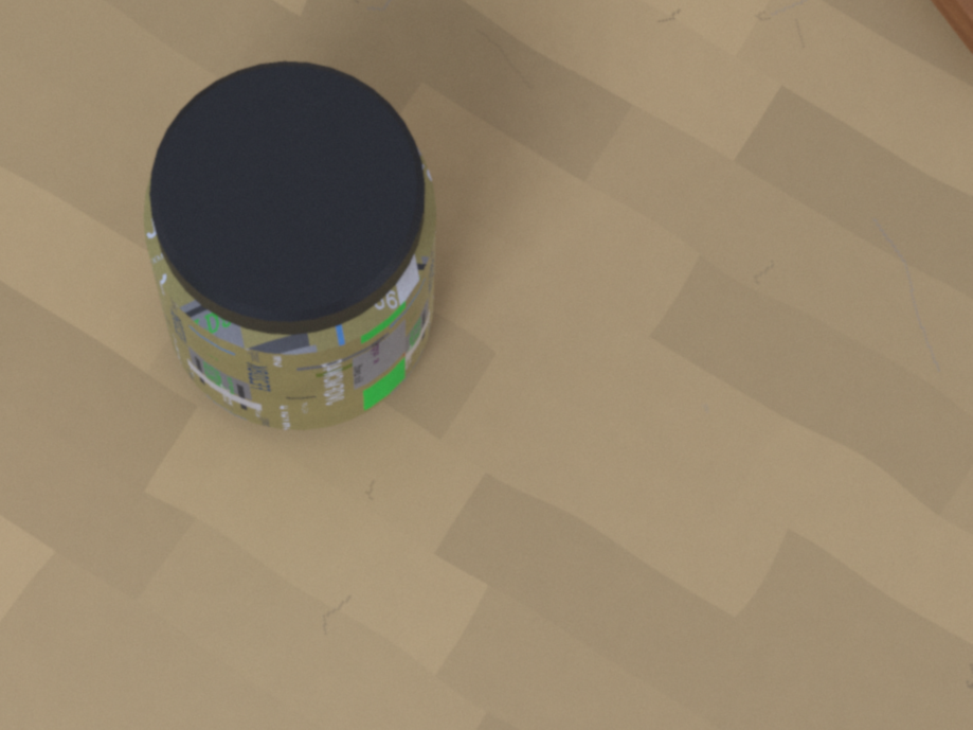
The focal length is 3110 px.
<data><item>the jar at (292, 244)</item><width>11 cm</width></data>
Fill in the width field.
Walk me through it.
True size = 11.0 cm (your figure)
No estimate is needed, so the answer is 11.0 cm.
